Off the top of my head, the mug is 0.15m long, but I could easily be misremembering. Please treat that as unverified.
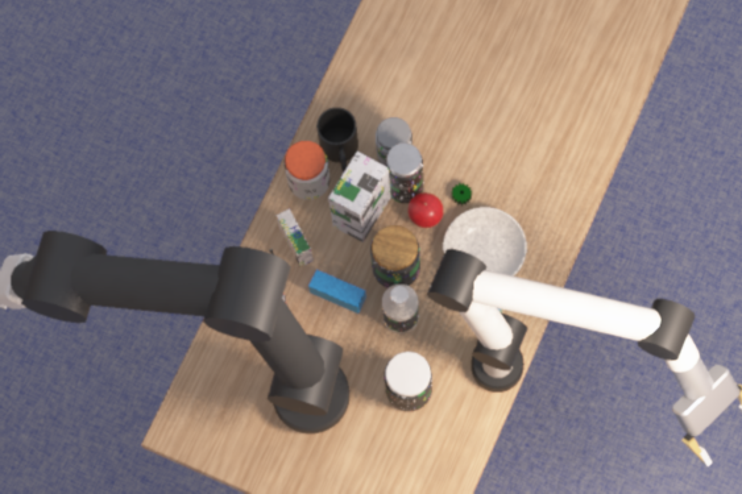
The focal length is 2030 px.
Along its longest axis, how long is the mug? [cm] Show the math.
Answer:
Distance from the camera ≈ 360.8 cm
Opposite edges: (333, 108), (343, 170)
Size in the image = sqrt((343 - 333)^2 + (170 - 108)^2) = 63 px
Actual size = distance from the camera * size in the image / focal length = 360.8 * 63 / 2030 = 11.2 cm
